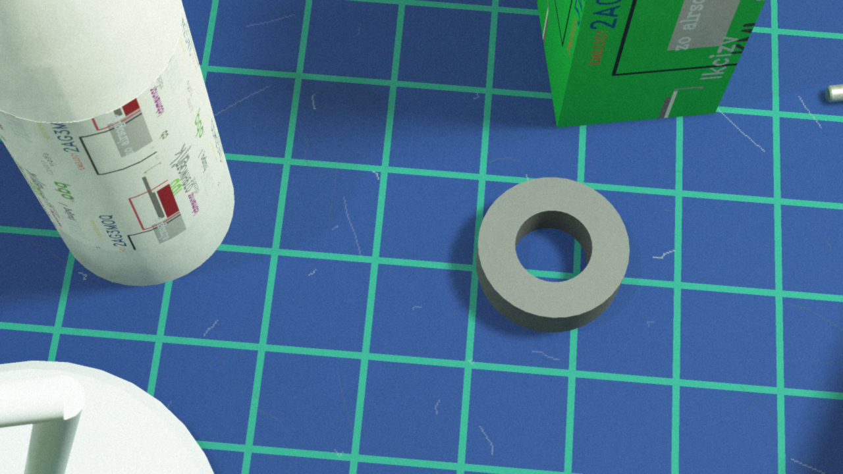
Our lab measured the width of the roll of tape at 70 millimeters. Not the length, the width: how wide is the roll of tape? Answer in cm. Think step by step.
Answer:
True size ≈ 7.0 cm (as stated)
There's nothing to calculate: the width is 7.0 cm.
